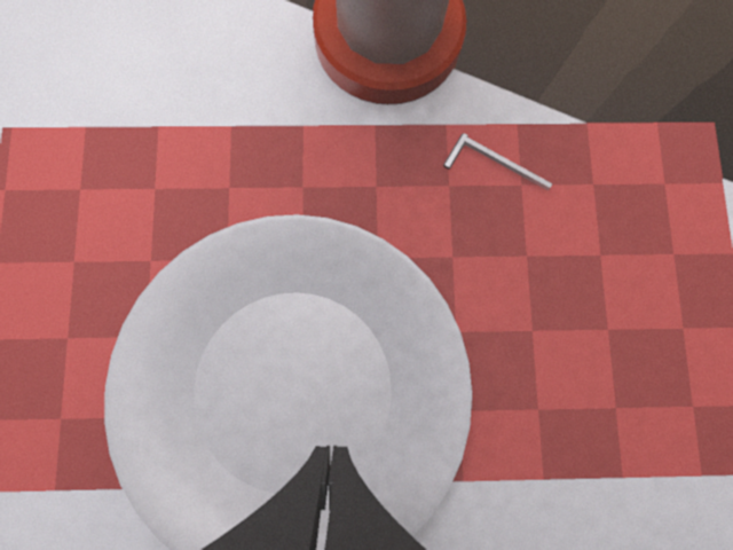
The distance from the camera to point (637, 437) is 0.289 metres.
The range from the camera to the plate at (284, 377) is 0.287 metres.
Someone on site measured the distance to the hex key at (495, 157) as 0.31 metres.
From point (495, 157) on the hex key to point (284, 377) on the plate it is 0.171 metres.
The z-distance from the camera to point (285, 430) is 0.28 metres.
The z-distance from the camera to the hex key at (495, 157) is 0.31 metres.
